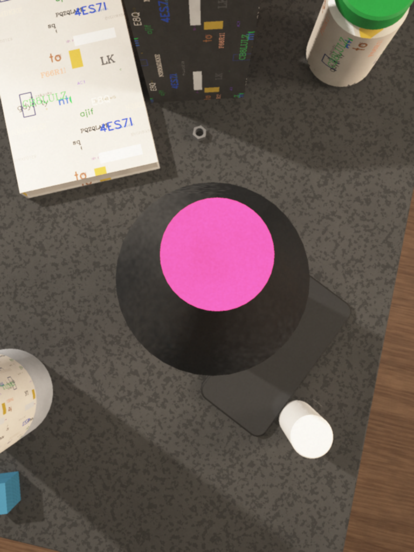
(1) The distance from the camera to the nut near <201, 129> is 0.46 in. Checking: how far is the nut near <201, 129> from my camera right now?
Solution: Roughly 16.8 in. The 0.46 in figure must have the wrong number or unit.
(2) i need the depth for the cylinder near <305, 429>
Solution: ~13.8 in.
